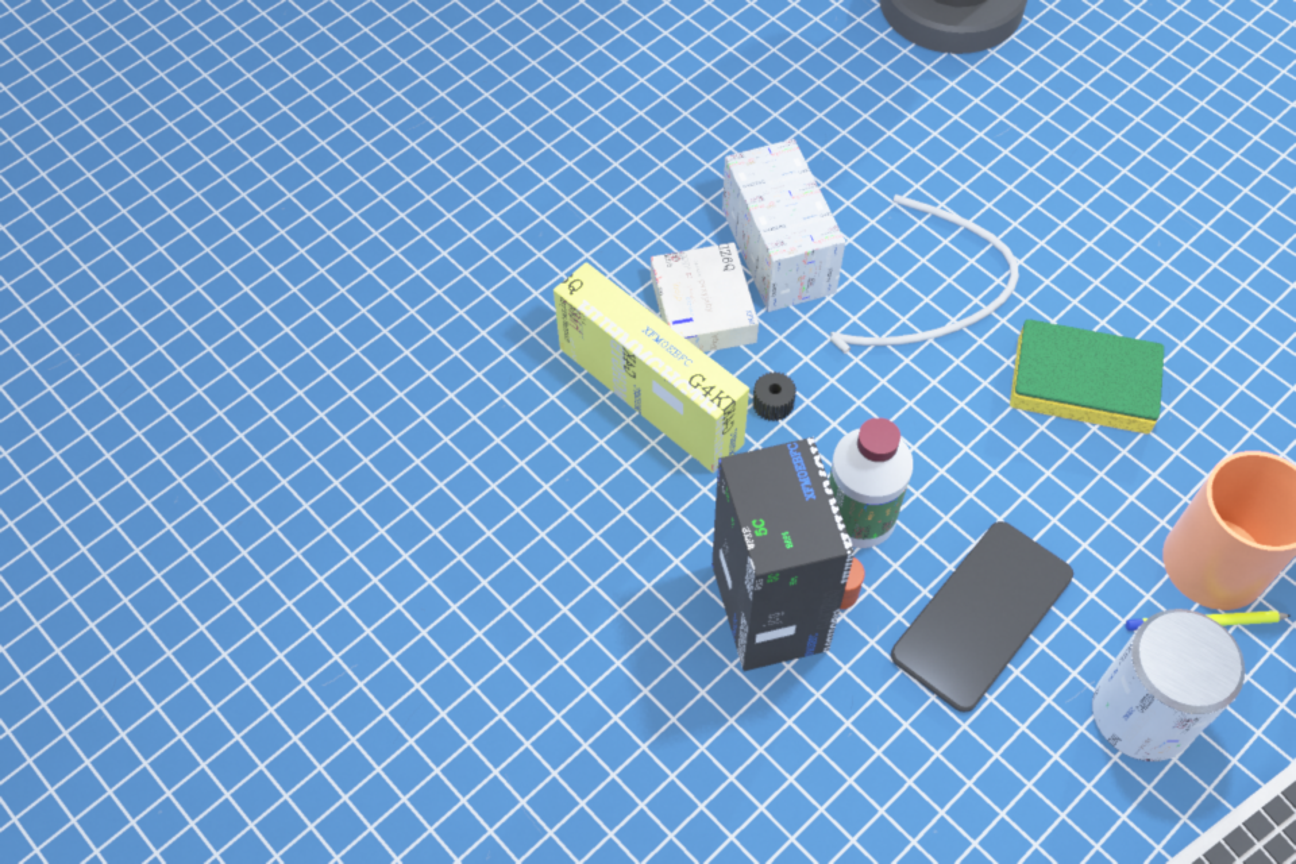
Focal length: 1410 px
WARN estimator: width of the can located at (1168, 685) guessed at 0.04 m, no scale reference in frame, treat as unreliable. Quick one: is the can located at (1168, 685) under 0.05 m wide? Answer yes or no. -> no
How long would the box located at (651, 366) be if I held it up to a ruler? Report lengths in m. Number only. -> 0.19
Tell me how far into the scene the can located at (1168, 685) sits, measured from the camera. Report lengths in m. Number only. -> 0.93
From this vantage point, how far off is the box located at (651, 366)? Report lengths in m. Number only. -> 1.09
